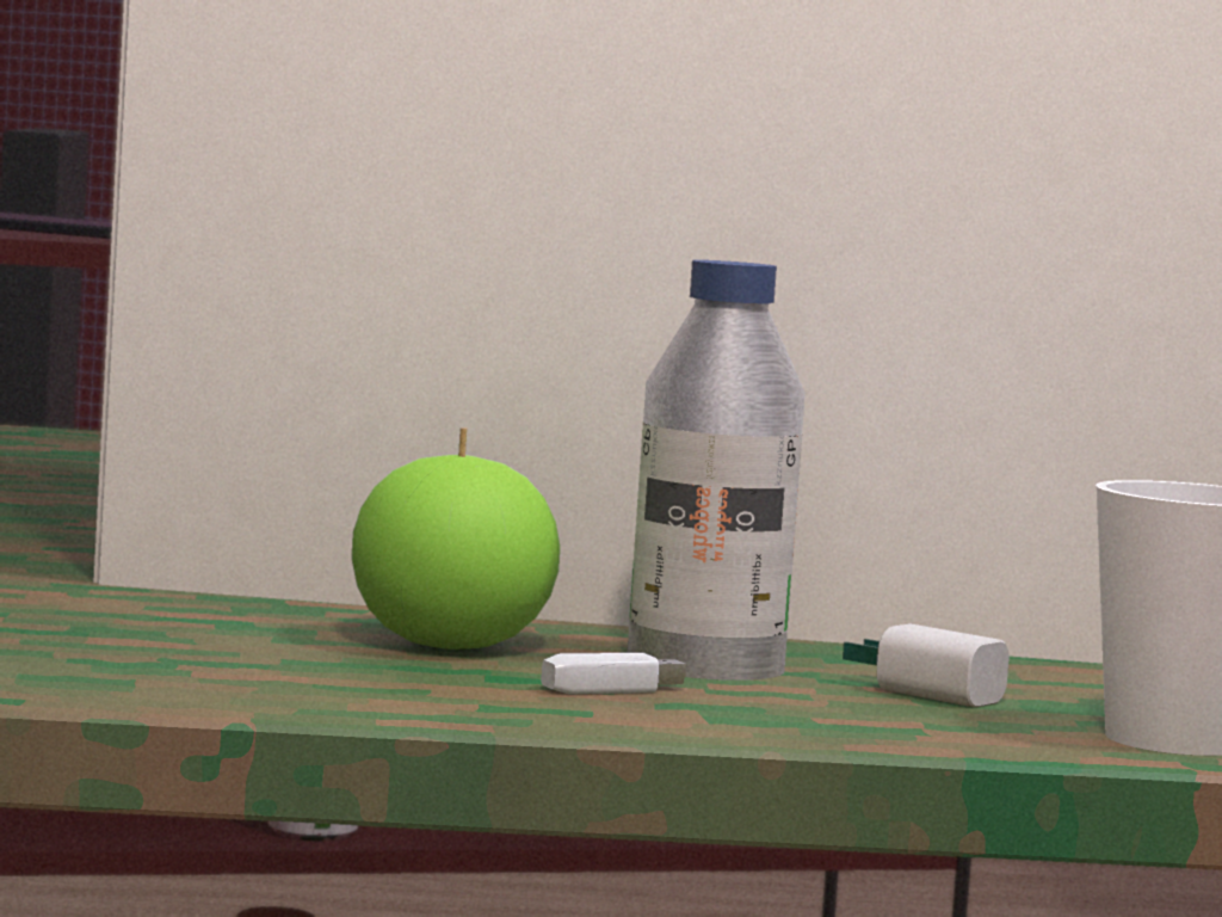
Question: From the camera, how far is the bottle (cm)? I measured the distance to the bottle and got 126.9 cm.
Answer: 126.9 cm

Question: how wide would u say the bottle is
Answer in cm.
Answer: 6.4 cm

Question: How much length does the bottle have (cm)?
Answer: 16.5 cm

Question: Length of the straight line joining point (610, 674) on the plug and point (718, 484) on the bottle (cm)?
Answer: 9.4 cm

